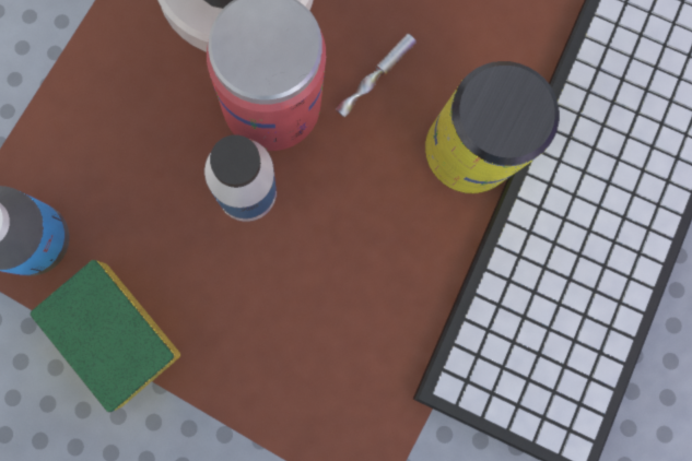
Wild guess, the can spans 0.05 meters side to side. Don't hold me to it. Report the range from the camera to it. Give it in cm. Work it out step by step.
True size ≈ 6.1 cm
Edge pixels: (455, 92), (526, 163)
Size in pixels = sqrt((526 - 455)^2 + (163 - 92)^2) = 100 px
Focal length ≈ 890 px
Distance = focal length * true size / size in pixels = 890 * 6.1 / 100 = 54.3 cm
